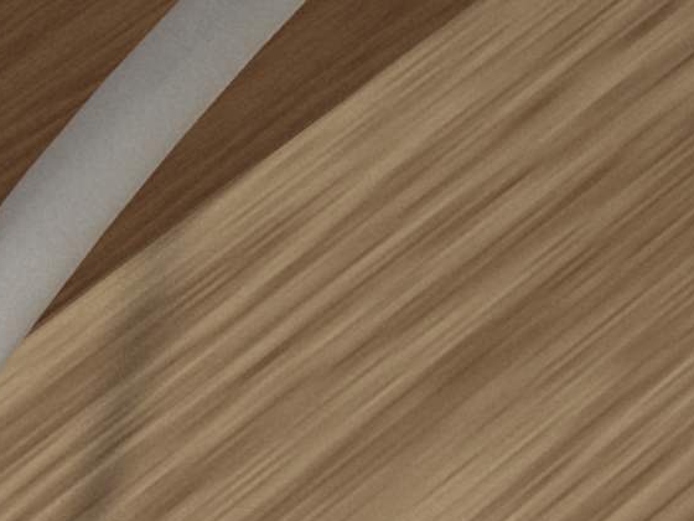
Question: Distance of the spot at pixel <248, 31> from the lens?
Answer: 254 mm.

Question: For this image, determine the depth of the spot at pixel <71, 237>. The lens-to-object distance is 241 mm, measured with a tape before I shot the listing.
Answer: 241 mm.

